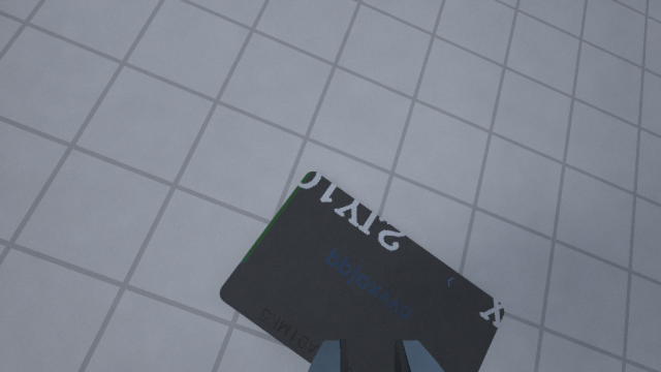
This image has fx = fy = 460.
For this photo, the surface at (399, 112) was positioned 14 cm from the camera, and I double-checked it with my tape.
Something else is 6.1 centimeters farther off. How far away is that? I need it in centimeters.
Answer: 20.1 centimeters
